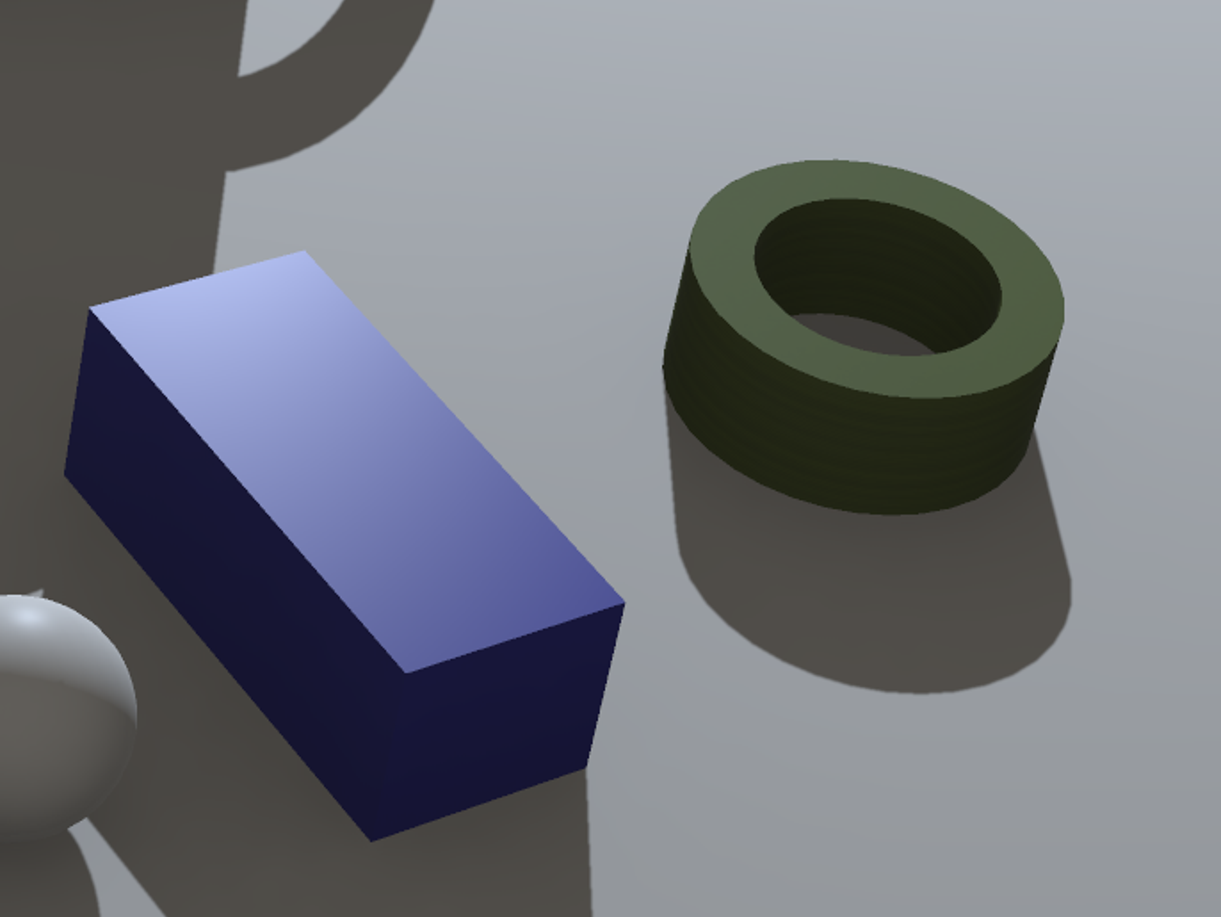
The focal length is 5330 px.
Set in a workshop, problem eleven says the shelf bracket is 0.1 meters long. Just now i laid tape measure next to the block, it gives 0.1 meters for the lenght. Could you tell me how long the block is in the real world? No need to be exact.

0.1 meters.

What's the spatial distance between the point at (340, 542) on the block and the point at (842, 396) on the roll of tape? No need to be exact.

0.1 meters.

